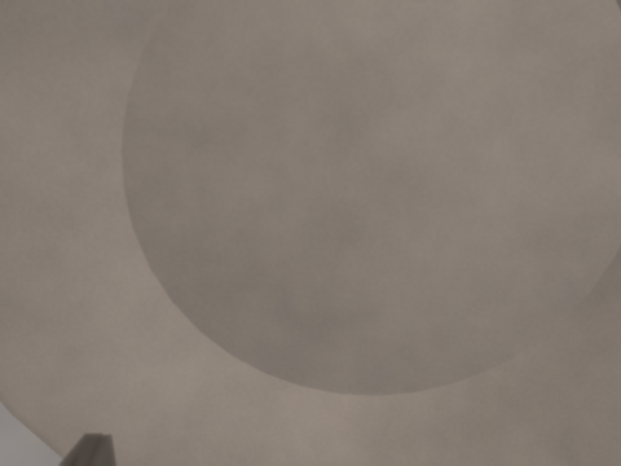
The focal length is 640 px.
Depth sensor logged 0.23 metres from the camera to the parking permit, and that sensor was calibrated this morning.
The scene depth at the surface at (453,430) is 0.207 metres.
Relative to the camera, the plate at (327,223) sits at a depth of 0.182 metres.
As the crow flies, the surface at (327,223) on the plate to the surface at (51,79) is 0.082 metres.
